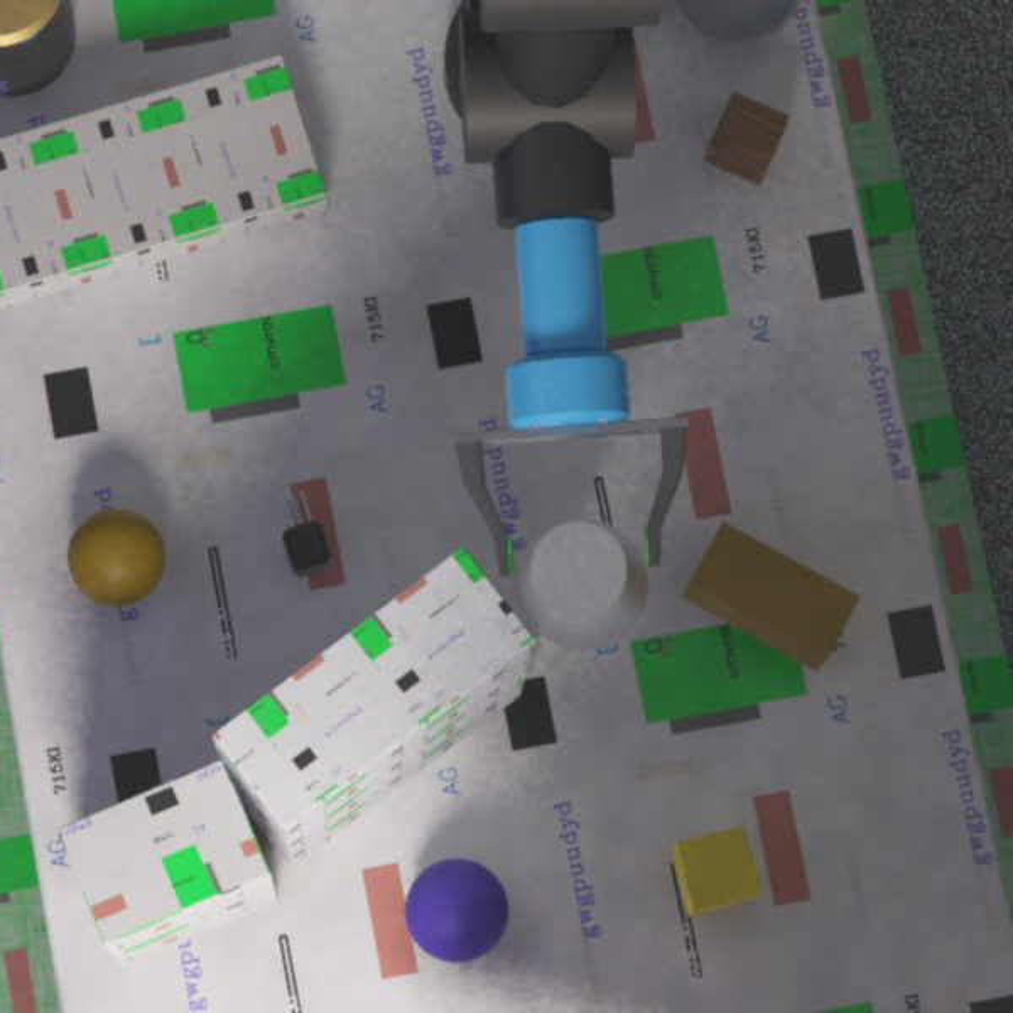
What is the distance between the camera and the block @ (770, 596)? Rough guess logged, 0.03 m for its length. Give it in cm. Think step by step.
True size ≈ 8.5 cm
Opposite edges: (701, 559), (839, 634)
Apparent size = sqrt((839 - 701)^2 + (634 - 559)^2) = 157 px
Focal length ≈ 4140 px
Depth = focal length * true size / apparent size = 4140 * 8.5 / 157 = 224.1 cm
